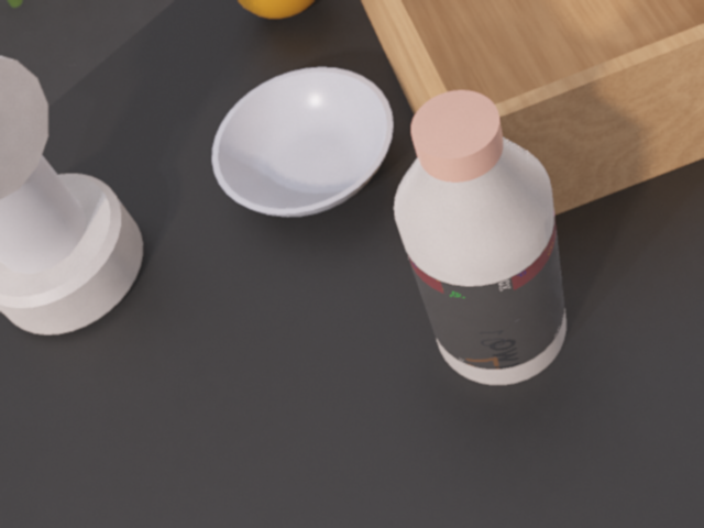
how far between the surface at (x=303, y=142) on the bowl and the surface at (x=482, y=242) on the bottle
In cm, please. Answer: 20.6 cm
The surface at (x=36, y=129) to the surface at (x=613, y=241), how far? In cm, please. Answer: 26.6 cm
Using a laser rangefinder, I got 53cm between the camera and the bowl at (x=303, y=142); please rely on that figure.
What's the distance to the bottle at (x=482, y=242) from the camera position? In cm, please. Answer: 34.6 cm
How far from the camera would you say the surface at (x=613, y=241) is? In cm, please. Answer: 45.7 cm
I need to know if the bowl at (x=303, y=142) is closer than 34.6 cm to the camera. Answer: No
